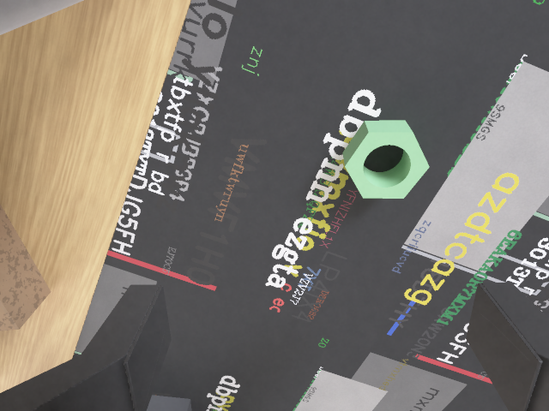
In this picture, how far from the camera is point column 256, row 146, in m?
about 0.16 metres
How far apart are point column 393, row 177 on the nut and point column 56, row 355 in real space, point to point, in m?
about 0.209 metres
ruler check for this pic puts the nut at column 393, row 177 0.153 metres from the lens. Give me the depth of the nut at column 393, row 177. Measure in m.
0.153 metres
